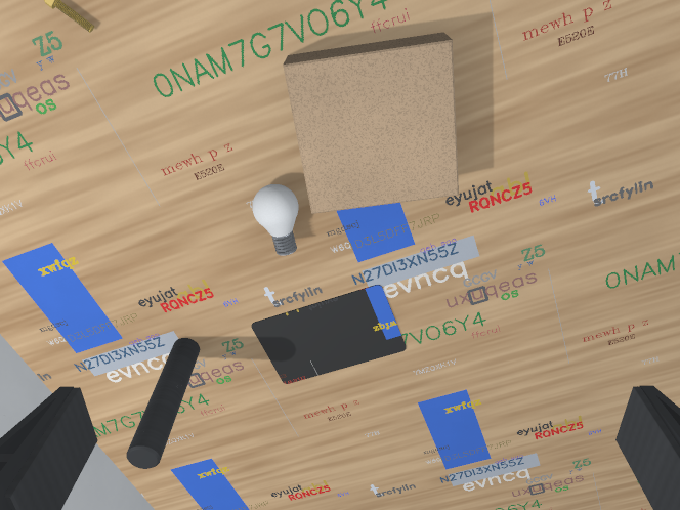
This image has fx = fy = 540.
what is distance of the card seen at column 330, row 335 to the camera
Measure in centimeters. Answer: 34.1
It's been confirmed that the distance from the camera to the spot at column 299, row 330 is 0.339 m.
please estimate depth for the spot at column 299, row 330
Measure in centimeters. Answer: 33.9
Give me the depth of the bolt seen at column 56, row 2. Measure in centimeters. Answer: 24.5
